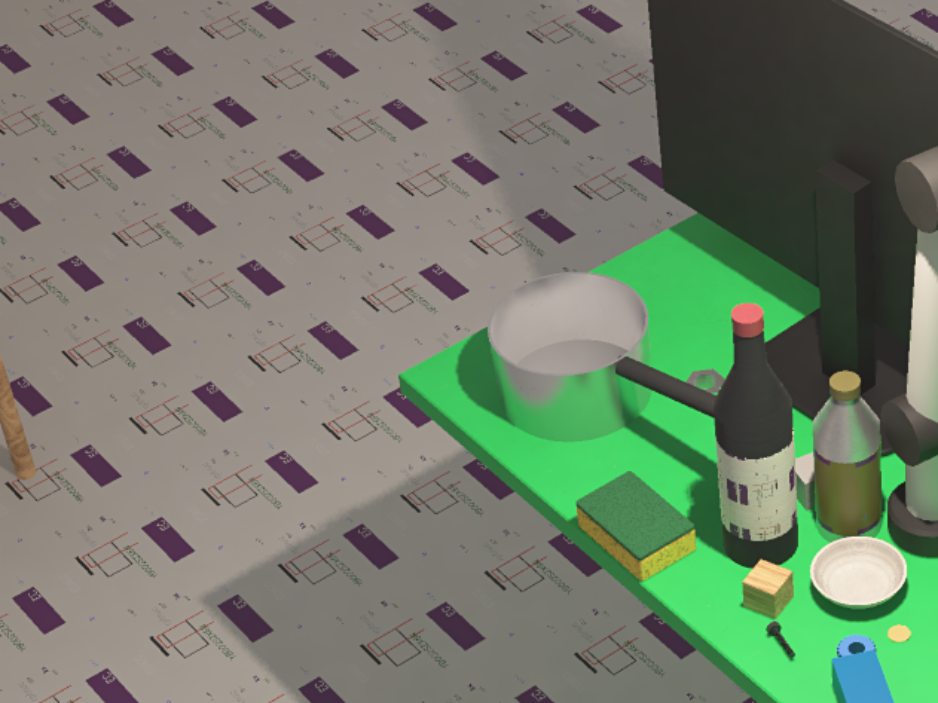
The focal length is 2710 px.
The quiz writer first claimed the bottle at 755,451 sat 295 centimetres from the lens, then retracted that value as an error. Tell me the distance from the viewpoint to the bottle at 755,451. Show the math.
True size: about 7.4 cm
Endpoints: (715, 438), (792, 433)
Apparent size = sqrt((792 - 715)^2 + (438 - 433)^2) = 77 px
Distance = focal length * true size / apparent size = 2710 * 7.4 / 77 = 260.4 cm
